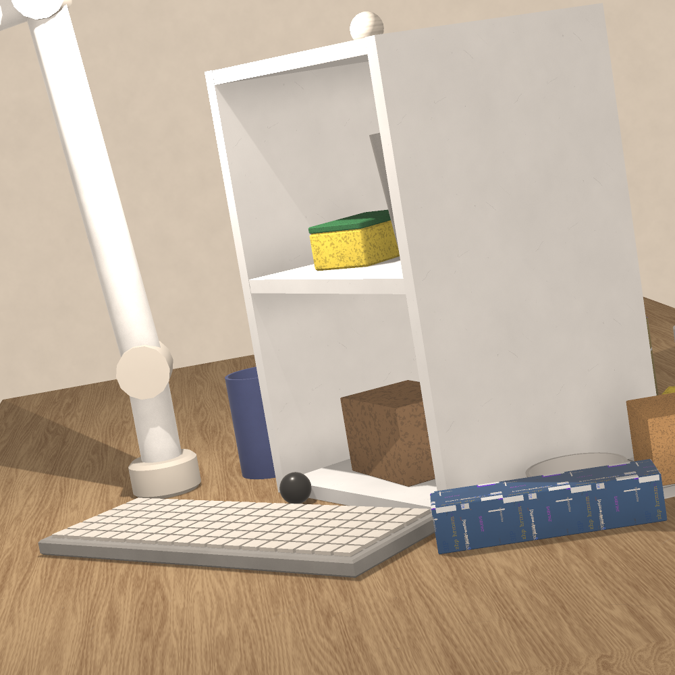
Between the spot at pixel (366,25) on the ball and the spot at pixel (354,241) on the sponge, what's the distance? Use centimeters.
about 21 cm
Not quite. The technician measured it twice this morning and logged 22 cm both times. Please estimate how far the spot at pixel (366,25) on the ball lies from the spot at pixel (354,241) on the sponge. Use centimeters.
22 cm
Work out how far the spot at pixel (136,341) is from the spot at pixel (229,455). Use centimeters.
about 22 cm
